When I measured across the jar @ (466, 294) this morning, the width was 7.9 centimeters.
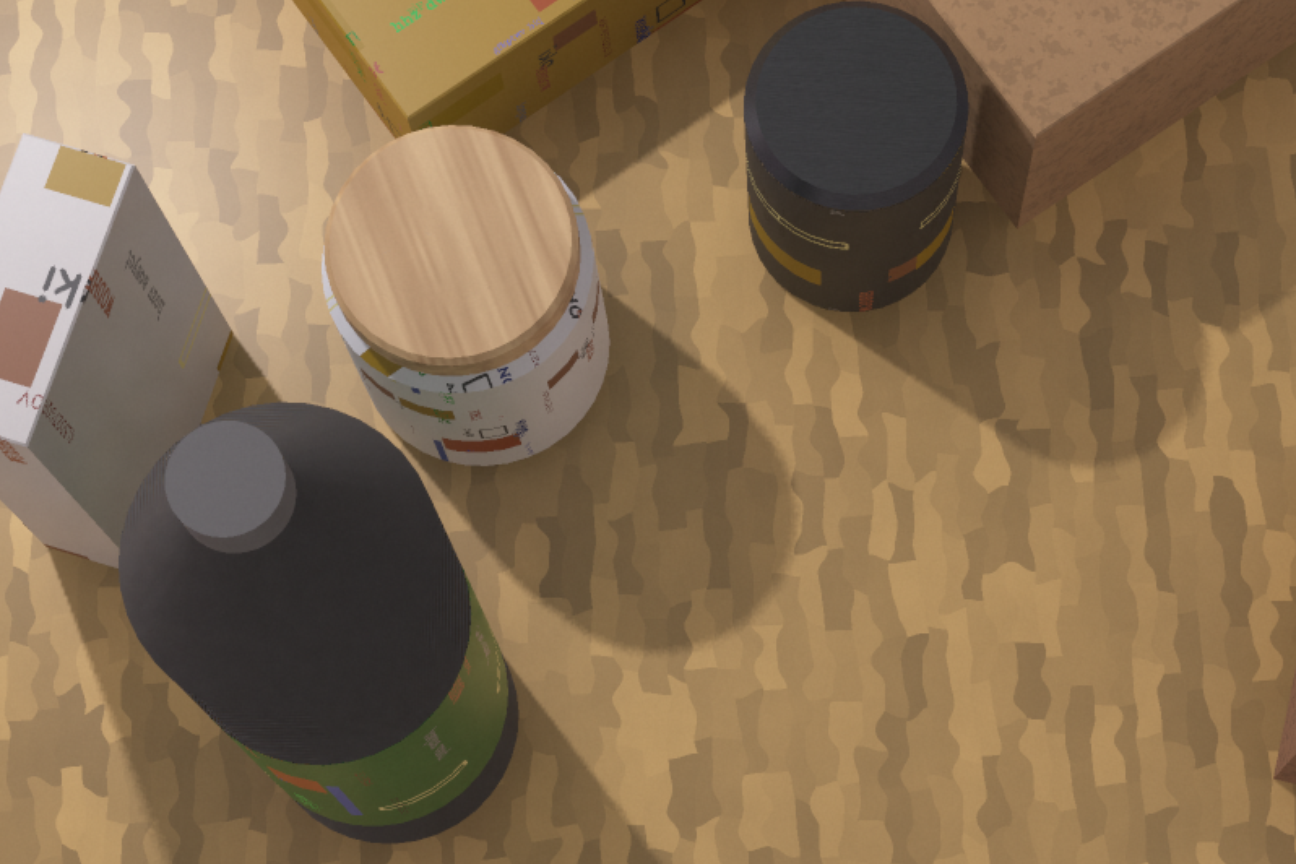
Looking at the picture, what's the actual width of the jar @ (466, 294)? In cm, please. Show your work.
Real span ~ 7.9 cm (your figure)
So the width is 7.9 cm.
